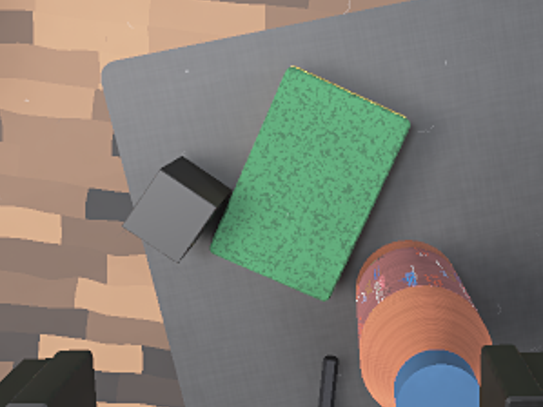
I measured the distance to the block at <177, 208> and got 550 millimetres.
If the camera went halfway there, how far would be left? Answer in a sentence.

It works out to 275 millimetres.

